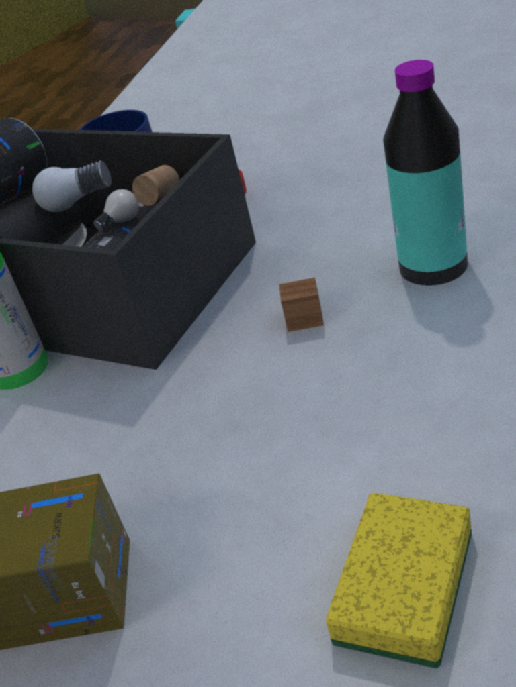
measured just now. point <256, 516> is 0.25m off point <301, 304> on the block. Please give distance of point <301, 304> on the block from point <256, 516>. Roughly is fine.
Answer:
0.25m
